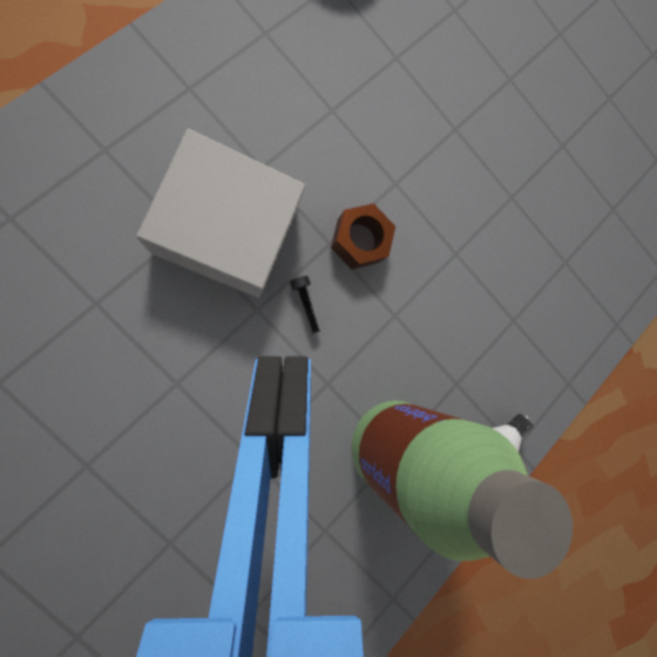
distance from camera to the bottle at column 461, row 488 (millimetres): 140
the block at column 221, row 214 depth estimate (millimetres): 193
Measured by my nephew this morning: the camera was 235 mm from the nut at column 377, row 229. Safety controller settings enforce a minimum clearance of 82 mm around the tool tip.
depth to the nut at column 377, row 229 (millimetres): 235
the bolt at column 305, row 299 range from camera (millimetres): 224
